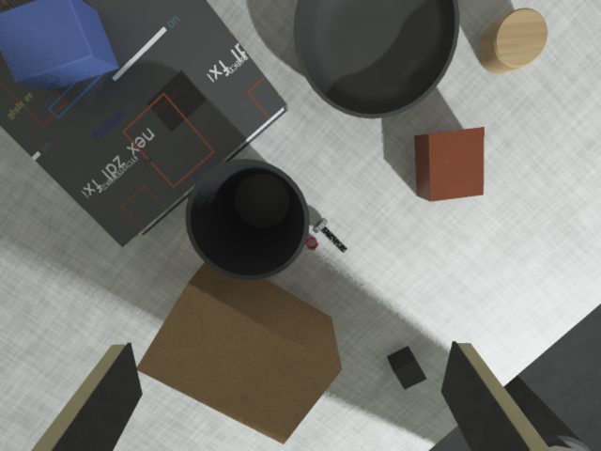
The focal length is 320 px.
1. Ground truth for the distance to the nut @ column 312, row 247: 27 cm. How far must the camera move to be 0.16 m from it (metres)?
0.11
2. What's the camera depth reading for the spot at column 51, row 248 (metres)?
0.271
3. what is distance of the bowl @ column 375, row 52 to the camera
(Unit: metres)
0.234
